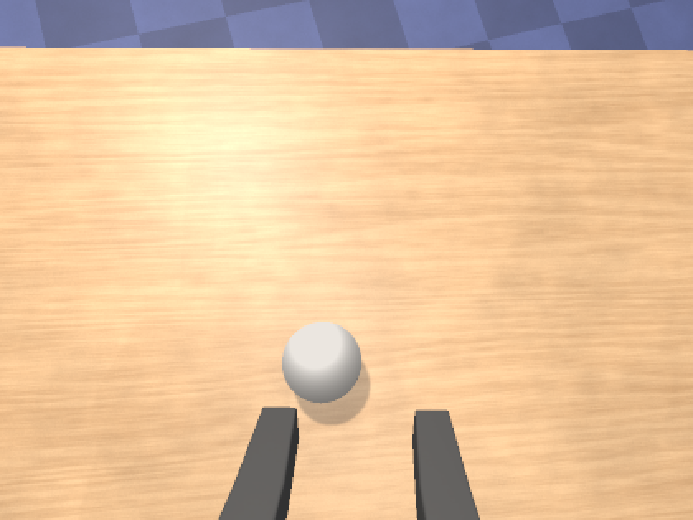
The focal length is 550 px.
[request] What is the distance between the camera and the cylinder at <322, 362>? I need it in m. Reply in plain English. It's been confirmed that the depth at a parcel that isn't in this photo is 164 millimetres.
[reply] 0.291 m from the camera.
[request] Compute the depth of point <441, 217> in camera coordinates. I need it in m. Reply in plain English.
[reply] 0.336 m or so.
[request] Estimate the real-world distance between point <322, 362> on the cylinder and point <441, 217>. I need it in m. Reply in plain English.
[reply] My estimate is 0.116 m.
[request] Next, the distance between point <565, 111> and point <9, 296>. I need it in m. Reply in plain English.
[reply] Straight line: 0.353 m.
